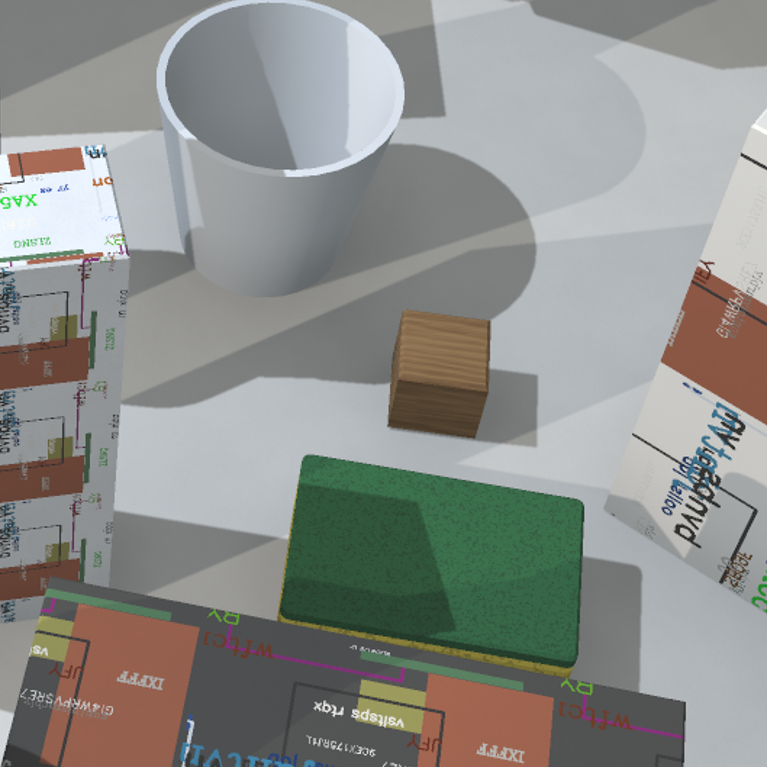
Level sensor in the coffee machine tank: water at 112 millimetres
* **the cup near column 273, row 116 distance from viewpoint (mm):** 774
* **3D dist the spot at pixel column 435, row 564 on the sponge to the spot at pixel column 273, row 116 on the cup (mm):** 191
